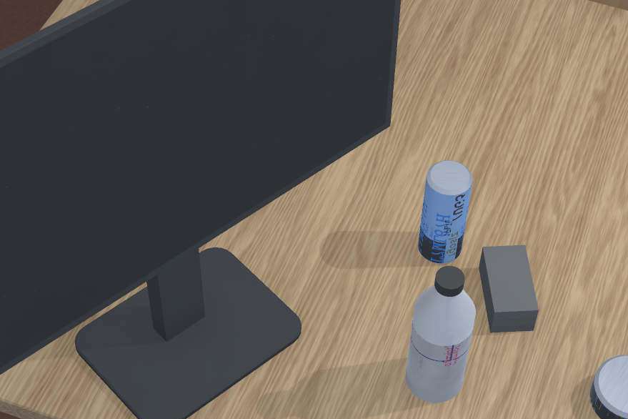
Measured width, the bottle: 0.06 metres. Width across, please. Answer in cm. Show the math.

Real size: about 6.0 cm (from the question)
So the width is 6.0 cm.
